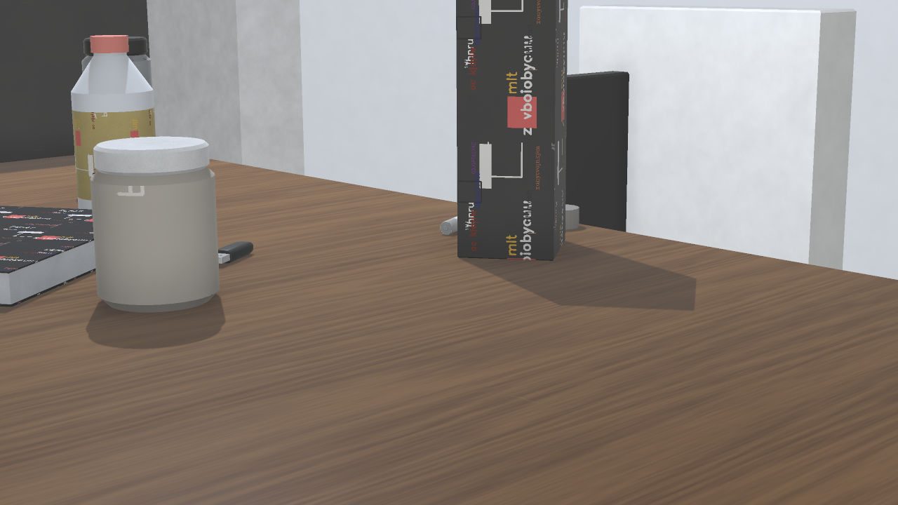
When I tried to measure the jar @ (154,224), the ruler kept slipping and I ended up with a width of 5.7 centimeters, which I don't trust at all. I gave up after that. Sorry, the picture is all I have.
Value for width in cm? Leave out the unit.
7.1
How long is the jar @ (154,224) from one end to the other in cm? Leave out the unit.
10.5
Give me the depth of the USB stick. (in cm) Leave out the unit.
92.1
